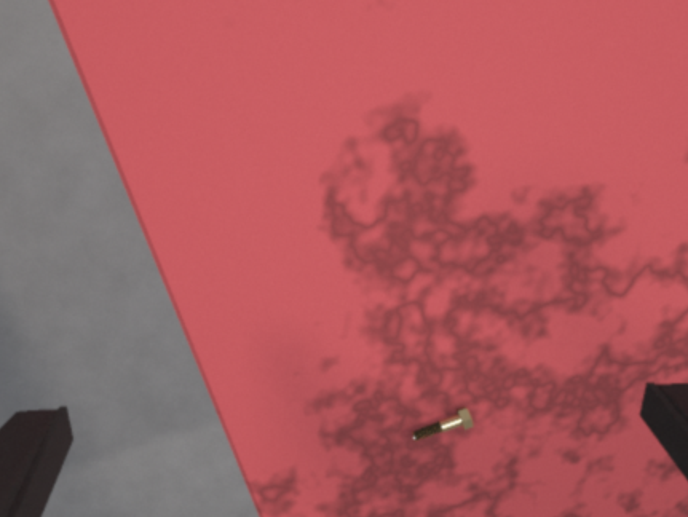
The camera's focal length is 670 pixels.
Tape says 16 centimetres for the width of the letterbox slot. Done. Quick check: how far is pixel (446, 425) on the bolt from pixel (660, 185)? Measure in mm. 125
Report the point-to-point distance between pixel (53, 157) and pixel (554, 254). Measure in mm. 897
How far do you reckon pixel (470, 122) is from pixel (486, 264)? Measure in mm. 57
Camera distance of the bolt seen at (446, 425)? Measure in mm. 282
